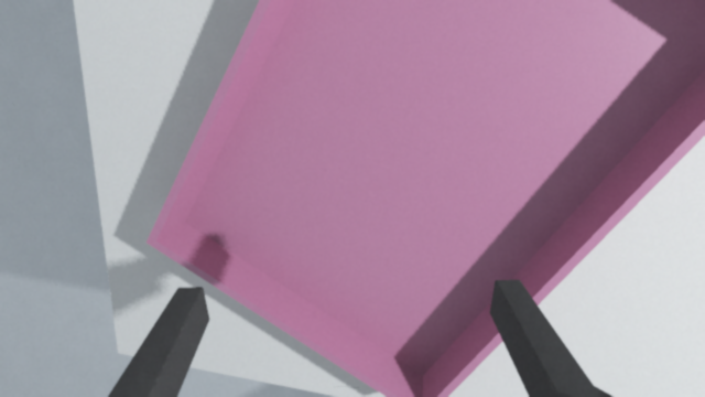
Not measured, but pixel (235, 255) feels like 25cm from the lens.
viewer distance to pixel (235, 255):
30cm
